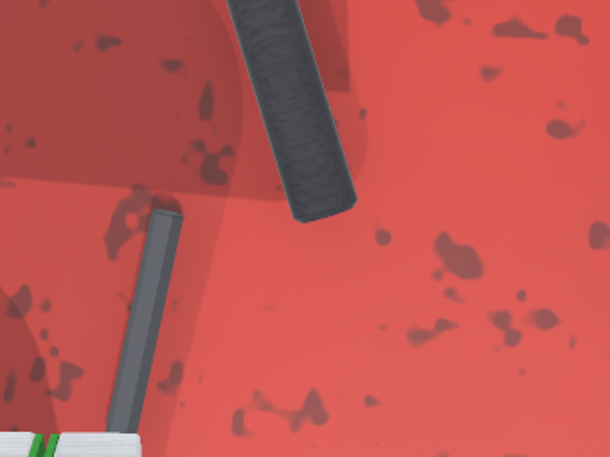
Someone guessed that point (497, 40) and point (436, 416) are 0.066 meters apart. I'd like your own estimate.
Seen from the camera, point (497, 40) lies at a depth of 0.171 meters.
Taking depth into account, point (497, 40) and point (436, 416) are 0.07 meters apart.
